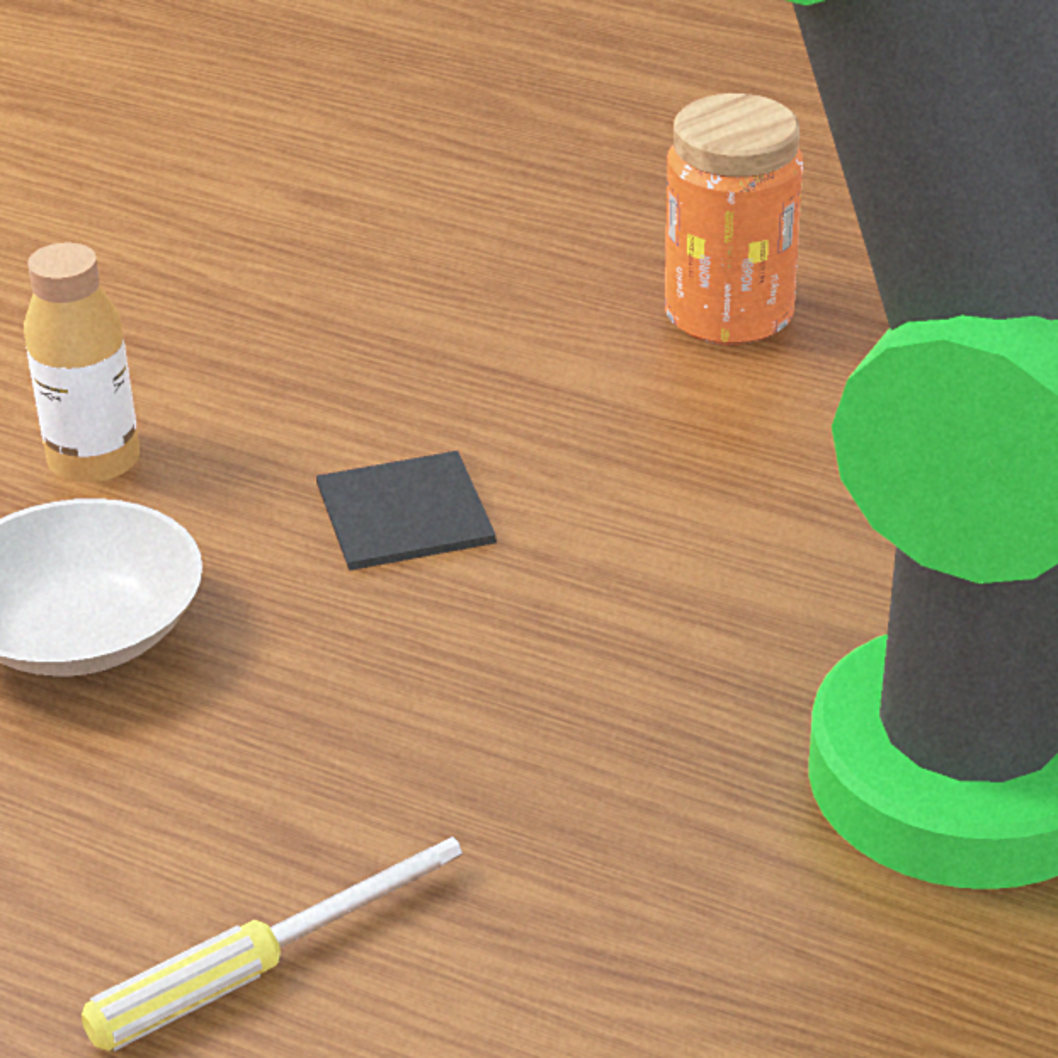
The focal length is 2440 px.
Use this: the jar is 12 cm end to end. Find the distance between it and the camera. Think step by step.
Physical size ≈ 12.0 cm (given)
Opposite edges: (731, 344), (736, 94)
Size in the image = √((736 − 731)² + (344 − 94)²) = 250 px
Distance from the camera = focal length × physical size / size in the image = 2440 × 12.0 / 250 = 117.1 cm
